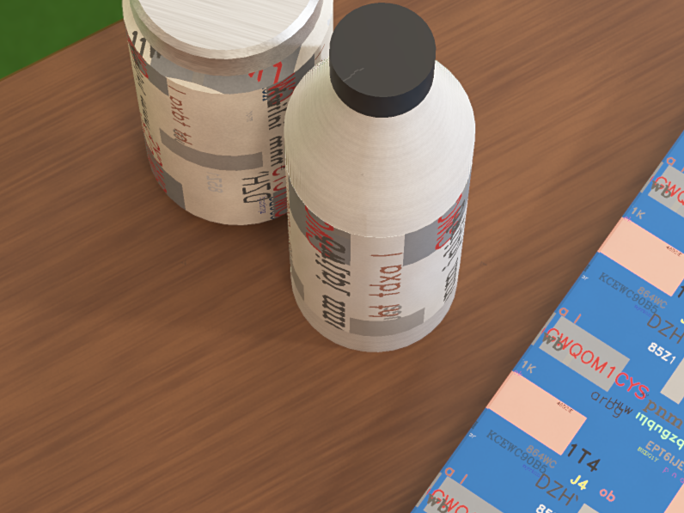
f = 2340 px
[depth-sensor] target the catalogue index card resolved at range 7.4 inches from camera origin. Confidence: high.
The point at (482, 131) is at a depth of 32.6 inches.
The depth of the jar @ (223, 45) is 27.6 inches.
